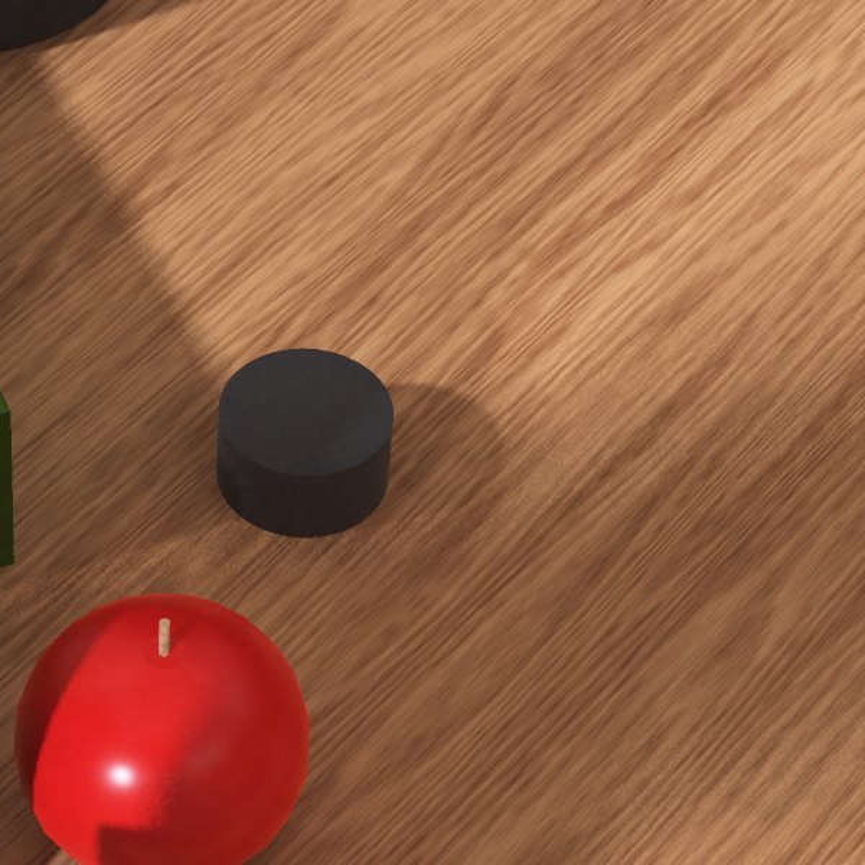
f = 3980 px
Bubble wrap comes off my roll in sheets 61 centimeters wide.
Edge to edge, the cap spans 4 centimeters.
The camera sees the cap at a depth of 99 centimeters.
